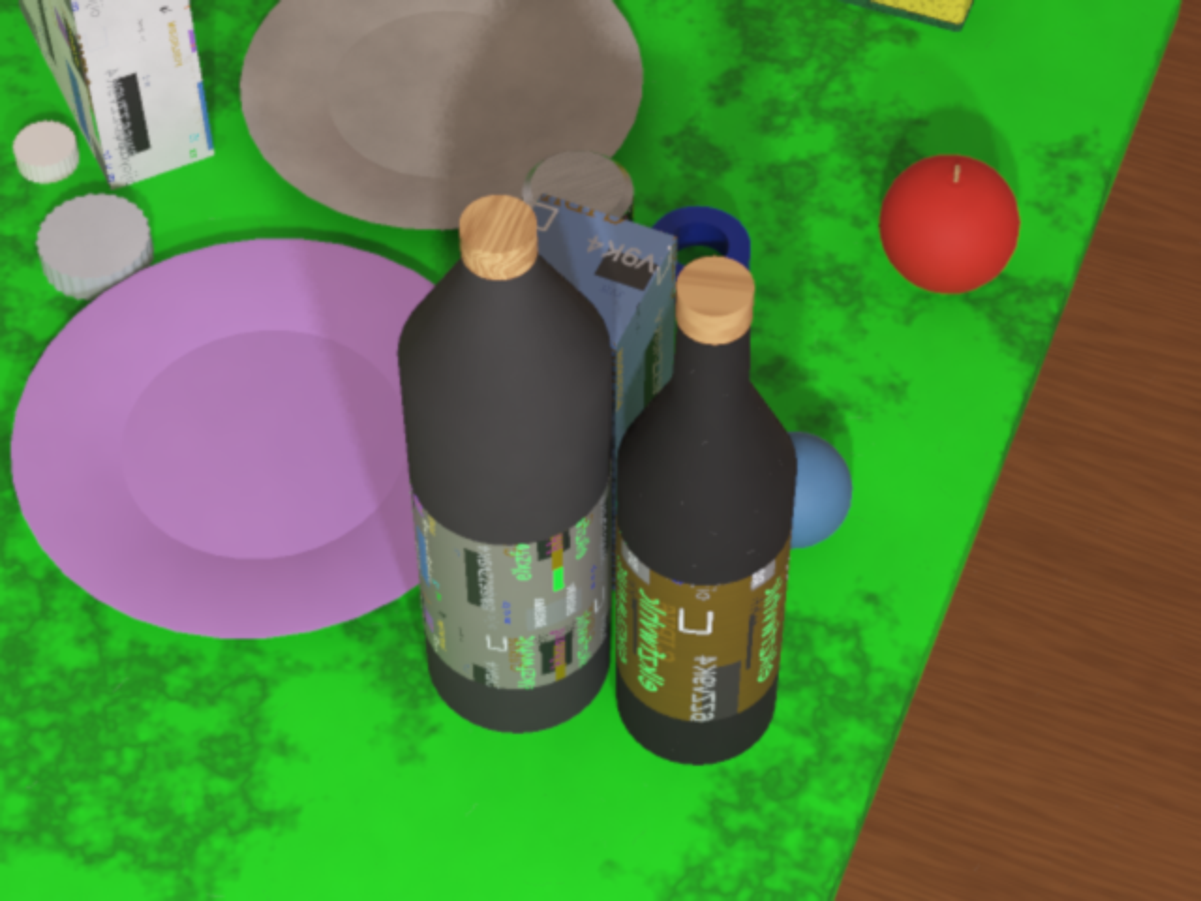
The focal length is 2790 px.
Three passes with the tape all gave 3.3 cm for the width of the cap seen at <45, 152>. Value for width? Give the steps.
Actual size = 3.3 cm (from the question)
There's nothing to calculate: the width is 3.3 cm.
